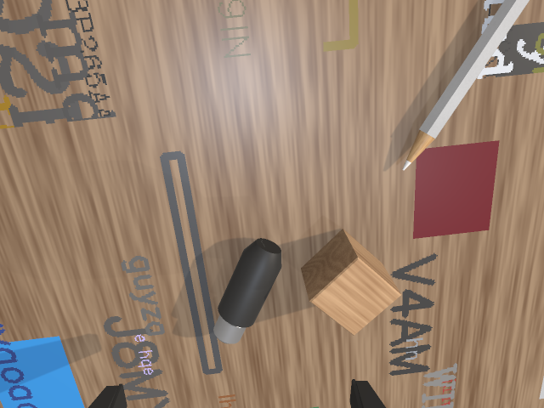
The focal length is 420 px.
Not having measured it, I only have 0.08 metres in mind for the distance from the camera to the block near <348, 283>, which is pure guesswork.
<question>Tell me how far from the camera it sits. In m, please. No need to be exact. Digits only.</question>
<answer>0.17</answer>
